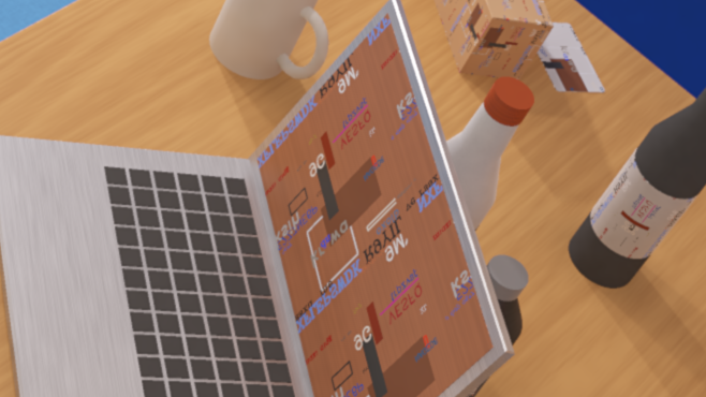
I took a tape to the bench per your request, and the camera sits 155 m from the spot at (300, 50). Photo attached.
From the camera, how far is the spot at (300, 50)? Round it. About 155 cm, going by the photo. Is 155 m a typo?
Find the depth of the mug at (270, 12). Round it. 146 cm.
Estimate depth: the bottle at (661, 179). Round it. 142 cm.
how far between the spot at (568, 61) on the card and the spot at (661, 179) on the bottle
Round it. 29 cm.
